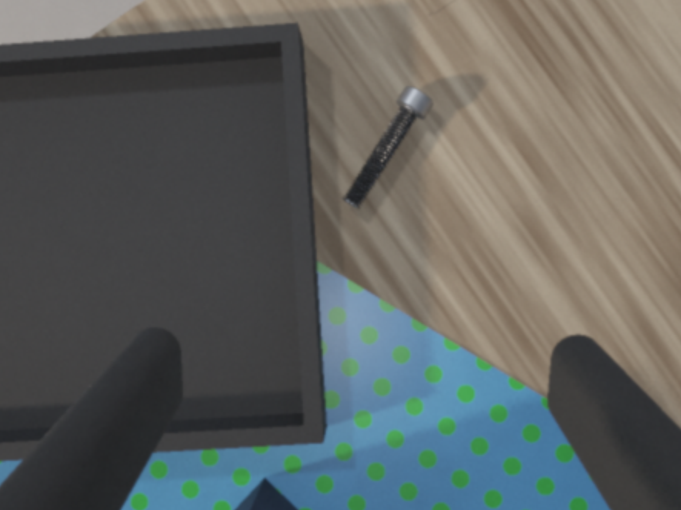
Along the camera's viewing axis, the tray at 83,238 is 9.2 inches out.
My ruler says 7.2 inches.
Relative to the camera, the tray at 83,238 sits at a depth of 7.2 inches.
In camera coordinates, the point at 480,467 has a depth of 7.1 inches.
